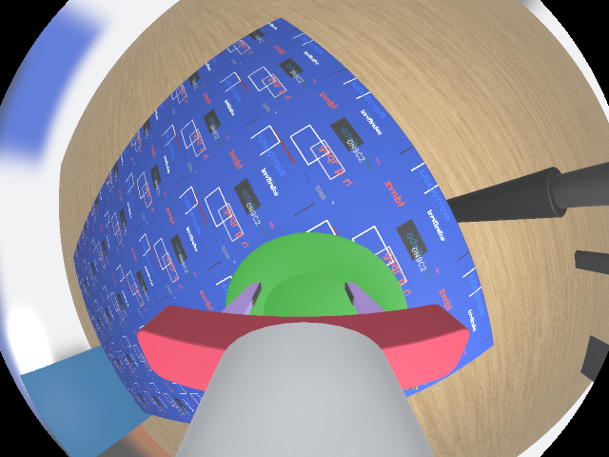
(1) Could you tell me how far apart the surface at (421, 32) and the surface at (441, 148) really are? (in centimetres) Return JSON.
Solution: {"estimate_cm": 90.4}
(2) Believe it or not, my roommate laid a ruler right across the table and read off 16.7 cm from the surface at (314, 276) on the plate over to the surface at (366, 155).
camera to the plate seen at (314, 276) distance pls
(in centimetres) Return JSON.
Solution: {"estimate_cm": 25.1}
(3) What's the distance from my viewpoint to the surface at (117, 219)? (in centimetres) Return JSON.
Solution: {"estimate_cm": 35.6}
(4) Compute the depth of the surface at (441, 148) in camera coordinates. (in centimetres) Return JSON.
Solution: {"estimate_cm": 75.1}
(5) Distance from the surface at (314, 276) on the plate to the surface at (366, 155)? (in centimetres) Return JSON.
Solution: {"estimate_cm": 16.7}
